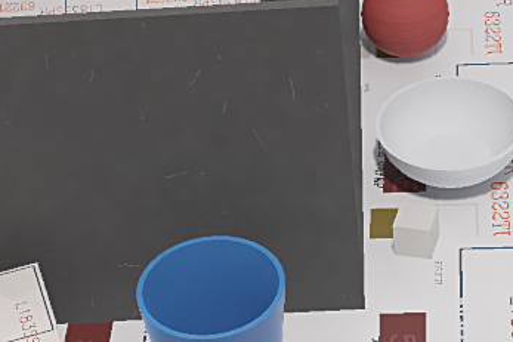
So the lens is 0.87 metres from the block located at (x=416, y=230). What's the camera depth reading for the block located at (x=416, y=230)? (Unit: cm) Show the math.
Distance from the camera: about 87.0 cm (as stated)
There's nothing to calculate: the depth is 87.0 cm.
